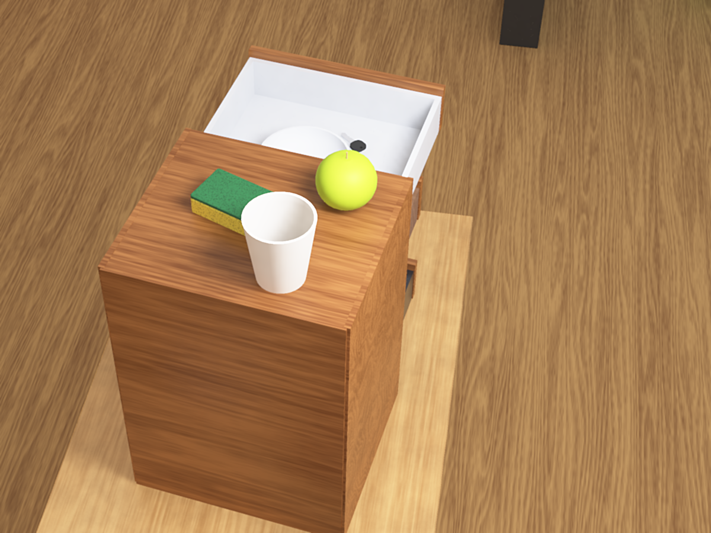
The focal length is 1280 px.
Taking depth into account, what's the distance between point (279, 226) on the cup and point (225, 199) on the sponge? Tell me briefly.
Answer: Around 10 cm, point to point.
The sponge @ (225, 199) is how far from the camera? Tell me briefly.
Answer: Roughly 163 cm from the viewpoint.
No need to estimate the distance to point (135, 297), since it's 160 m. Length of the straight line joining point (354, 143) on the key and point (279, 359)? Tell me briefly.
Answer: I get 43 cm.
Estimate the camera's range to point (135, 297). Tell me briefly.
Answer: That 160 m doesn't fit this picture. I'd estimate 160 cm.
